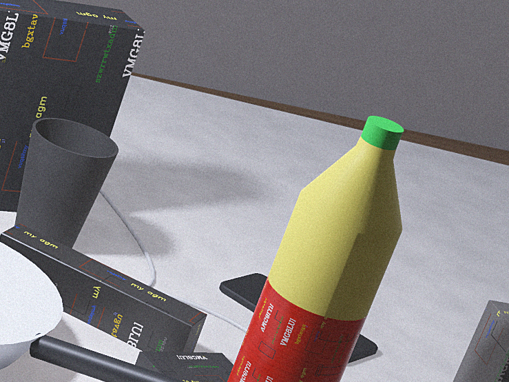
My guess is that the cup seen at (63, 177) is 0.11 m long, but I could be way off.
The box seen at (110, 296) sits 1.7 m from the camera.
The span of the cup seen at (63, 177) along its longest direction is 0.12 m.
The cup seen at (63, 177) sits 1.8 m from the camera.
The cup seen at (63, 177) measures 0.08 m across.
